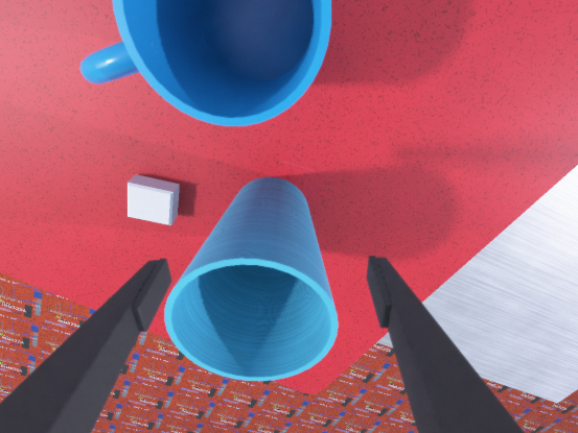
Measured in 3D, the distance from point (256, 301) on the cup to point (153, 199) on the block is 0.094 m.
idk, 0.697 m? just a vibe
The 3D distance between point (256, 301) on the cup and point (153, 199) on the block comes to 0.094 m.
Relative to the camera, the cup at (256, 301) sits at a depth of 0.205 m.
